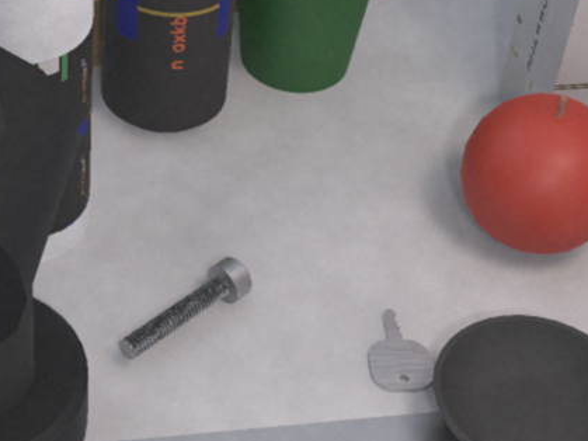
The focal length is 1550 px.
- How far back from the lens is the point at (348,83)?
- approximately 818 mm
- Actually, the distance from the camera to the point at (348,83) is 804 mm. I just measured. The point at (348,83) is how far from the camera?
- 804 mm
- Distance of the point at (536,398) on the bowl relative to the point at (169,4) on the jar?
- approximately 239 mm
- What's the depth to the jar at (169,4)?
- approximately 701 mm
